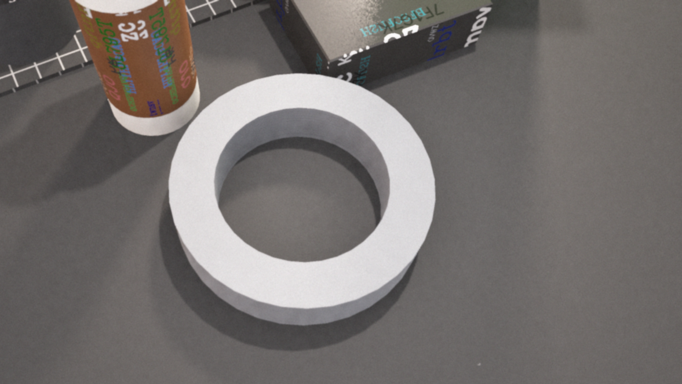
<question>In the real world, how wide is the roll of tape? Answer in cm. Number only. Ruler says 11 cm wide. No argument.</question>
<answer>11</answer>
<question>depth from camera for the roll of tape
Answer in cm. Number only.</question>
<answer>28</answer>
